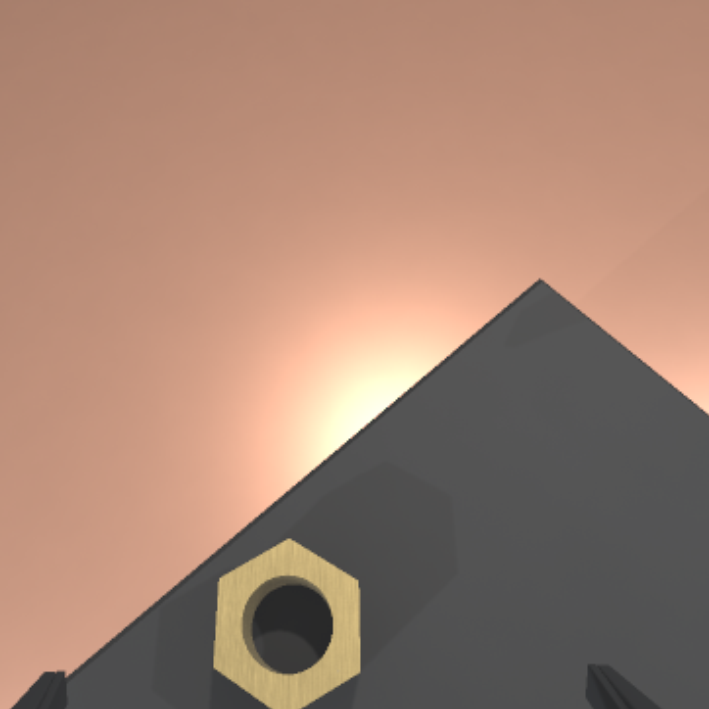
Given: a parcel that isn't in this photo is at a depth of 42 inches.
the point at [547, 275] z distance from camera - 38 inches
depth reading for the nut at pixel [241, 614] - 7 inches
